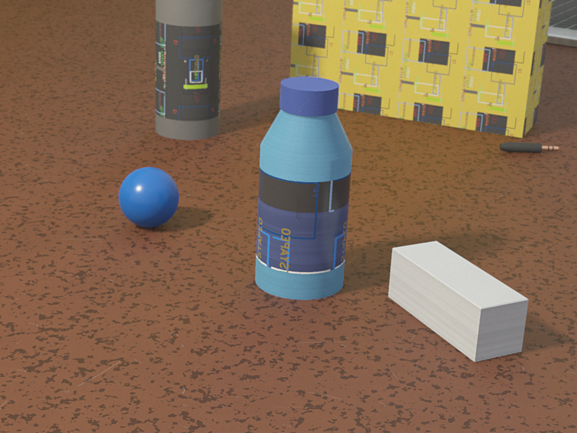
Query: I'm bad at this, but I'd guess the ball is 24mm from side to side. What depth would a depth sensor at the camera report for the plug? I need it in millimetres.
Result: Around 841mm
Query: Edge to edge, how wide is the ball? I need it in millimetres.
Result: Around 35mm
